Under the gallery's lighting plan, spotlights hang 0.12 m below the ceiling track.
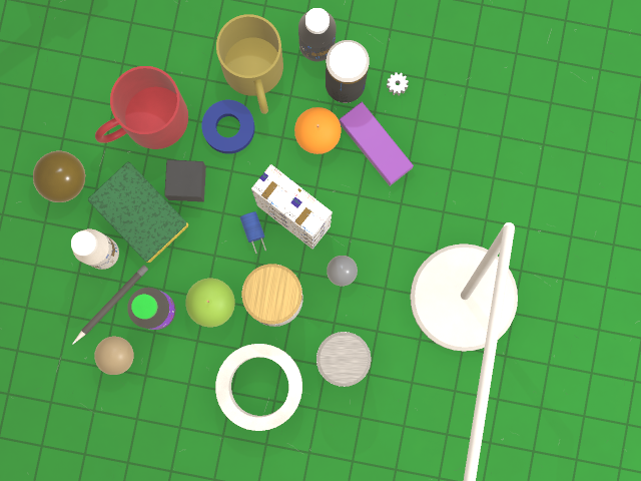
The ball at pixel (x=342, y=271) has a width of 0.04 m.
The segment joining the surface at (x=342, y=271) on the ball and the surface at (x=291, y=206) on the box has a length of 0.16 m.
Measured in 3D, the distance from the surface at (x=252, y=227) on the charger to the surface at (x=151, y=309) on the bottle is 0.19 m.
